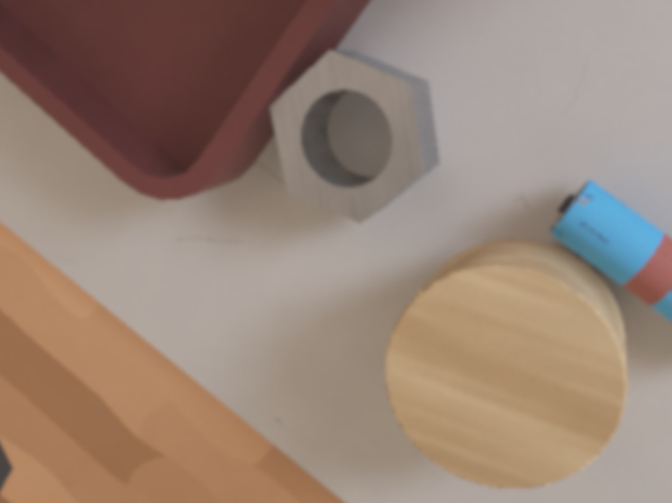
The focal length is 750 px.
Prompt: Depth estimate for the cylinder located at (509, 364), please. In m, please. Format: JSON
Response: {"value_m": 0.156}

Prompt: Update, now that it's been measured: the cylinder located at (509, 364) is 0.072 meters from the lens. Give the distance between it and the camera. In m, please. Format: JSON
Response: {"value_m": 0.072}

